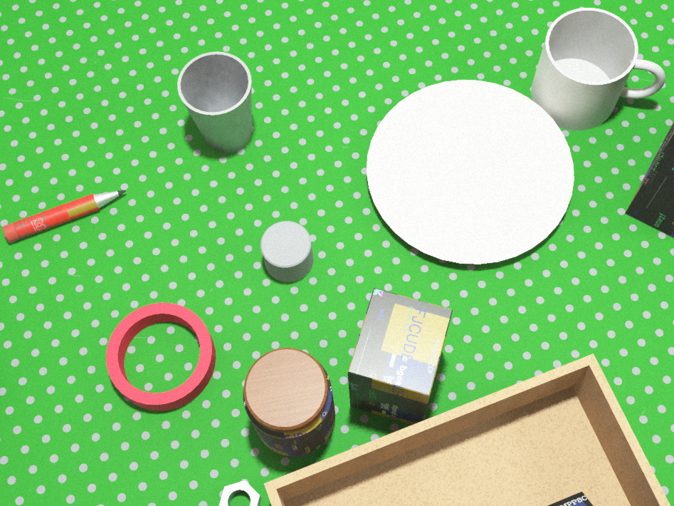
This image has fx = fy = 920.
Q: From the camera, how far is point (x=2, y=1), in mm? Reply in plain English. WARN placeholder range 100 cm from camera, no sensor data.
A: 1041 mm, roughly.
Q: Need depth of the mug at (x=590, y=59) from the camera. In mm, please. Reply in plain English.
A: Somewhere near 977 mm.
